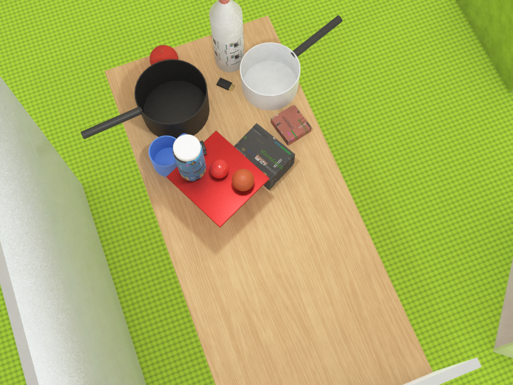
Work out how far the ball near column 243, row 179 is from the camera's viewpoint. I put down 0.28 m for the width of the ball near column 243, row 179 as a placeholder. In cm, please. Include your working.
Real size ≈ 5.5 cm
Edge pixels: (235, 172), (250, 187)
Size in pixels = √((250 − 235)² + (187 − 172)²) = 21 px
Focal length ≈ 660 px
Depth = focal length × real size ÷ size in pixels = 660 × 5.5 ÷ 21 = 172.9 cm
